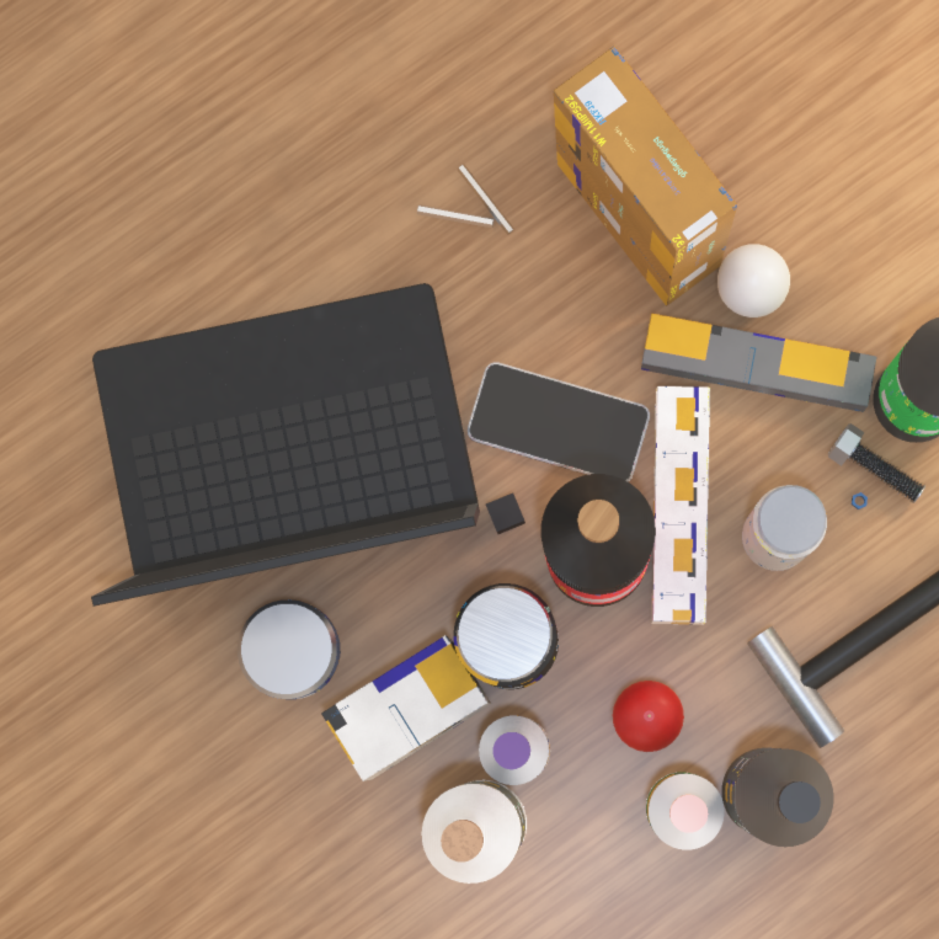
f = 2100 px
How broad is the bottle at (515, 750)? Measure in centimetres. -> That'd be about 6 cm.
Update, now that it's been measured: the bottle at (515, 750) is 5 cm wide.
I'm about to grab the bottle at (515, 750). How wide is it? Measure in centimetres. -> The answer is 5 cm.
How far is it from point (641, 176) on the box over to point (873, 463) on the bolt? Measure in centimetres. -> 30 cm
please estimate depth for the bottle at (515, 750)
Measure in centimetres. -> The depth is 147 cm.
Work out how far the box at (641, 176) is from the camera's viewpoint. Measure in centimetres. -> 144 cm from the camera.
